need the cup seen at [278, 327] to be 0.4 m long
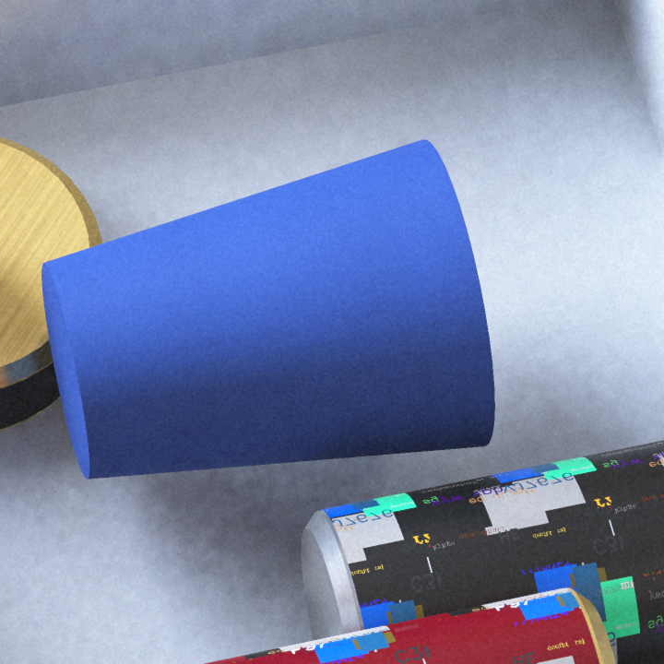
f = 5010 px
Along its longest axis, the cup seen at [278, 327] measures 0.12 m.
